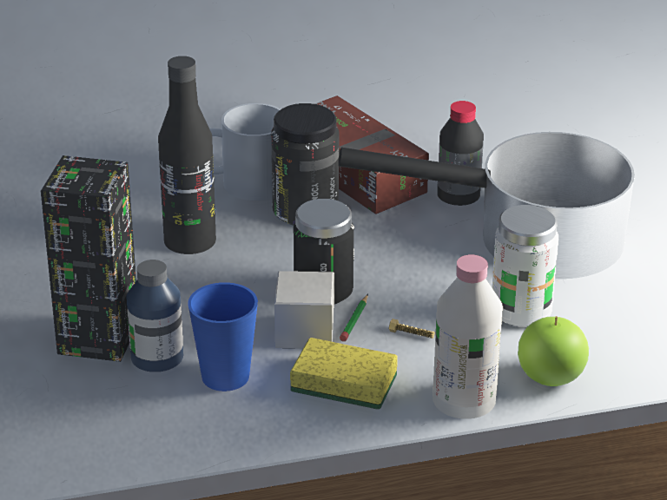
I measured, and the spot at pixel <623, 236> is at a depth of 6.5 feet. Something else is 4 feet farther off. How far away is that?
10.5 feet
